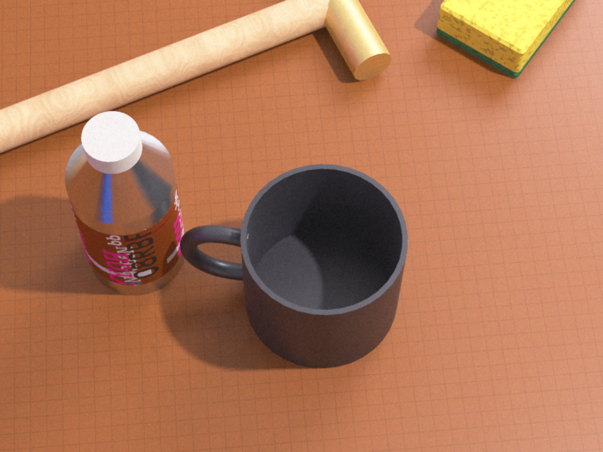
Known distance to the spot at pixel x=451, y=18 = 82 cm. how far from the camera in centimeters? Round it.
According to the information above, 82 cm.
